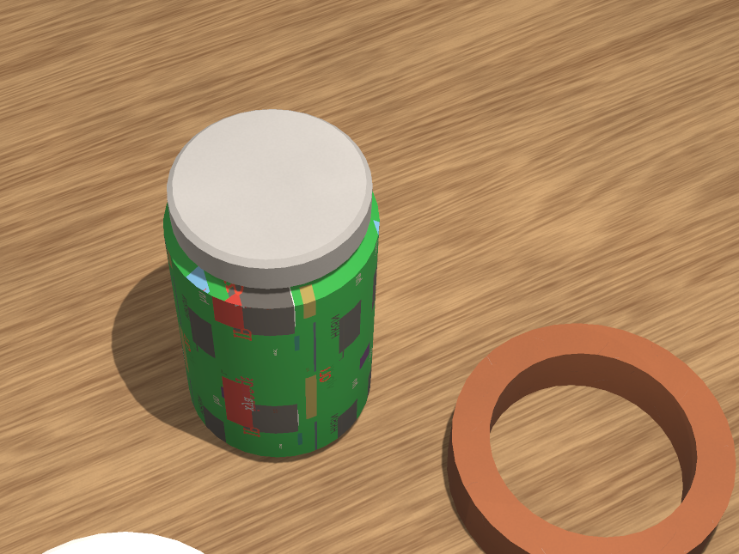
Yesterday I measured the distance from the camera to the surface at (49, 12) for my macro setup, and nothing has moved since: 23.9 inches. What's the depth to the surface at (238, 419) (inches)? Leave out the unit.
17.8
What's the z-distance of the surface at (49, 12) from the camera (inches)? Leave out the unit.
23.9
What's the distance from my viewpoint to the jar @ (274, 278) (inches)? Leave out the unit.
15.1
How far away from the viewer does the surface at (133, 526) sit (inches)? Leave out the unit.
18.1
